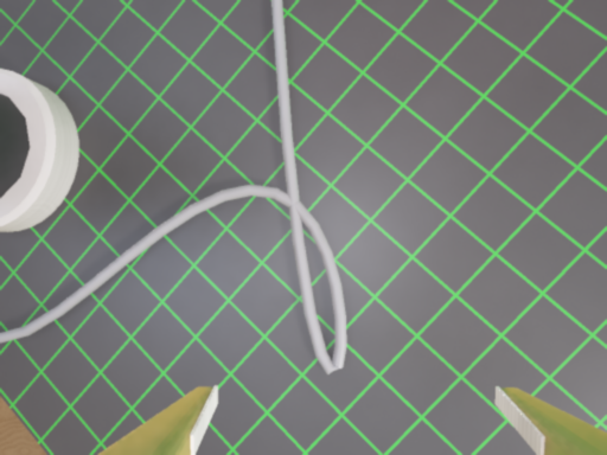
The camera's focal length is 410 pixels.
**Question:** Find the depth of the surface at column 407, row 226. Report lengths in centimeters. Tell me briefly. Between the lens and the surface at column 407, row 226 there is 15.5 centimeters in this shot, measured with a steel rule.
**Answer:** 15.5 centimeters from the camera.

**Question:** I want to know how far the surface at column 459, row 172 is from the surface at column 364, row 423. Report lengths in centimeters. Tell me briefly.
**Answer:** 10.1 centimeters

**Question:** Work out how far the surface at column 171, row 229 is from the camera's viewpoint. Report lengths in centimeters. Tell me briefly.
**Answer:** The camera is 17 centimeters from the surface at column 171, row 229.

